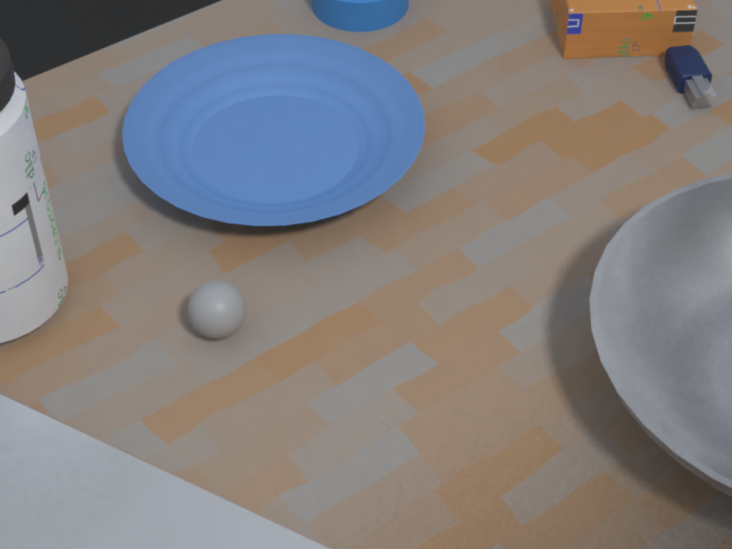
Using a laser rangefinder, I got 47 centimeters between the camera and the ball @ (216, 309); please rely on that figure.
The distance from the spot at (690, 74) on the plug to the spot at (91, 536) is 32.5 centimeters.
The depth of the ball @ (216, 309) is 47 centimeters.
